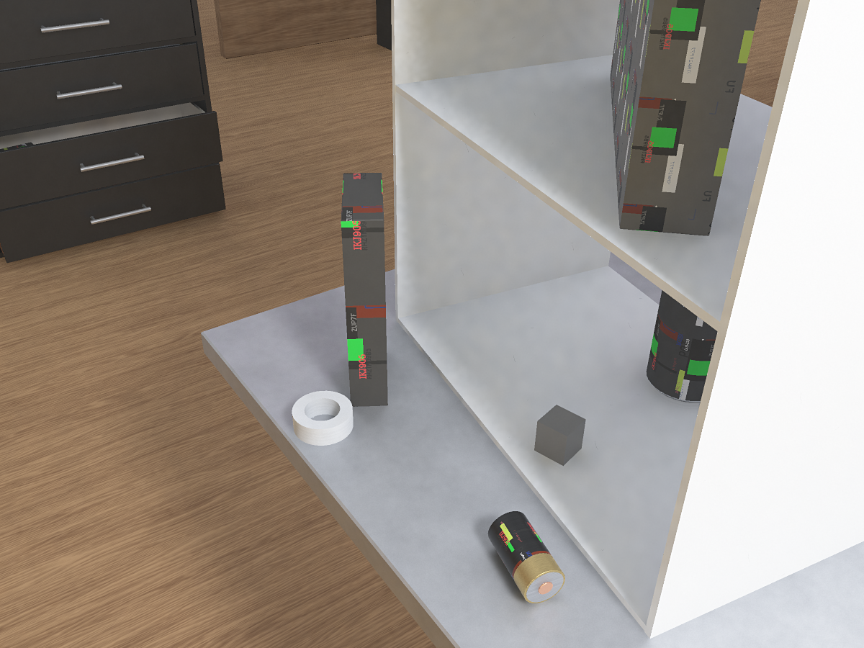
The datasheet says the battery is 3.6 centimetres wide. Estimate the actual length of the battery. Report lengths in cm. 7.8 centimetres
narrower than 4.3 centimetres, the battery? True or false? true
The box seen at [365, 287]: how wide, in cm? 3.9 centimetres
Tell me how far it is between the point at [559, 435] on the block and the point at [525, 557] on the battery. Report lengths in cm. 15.3 centimetres
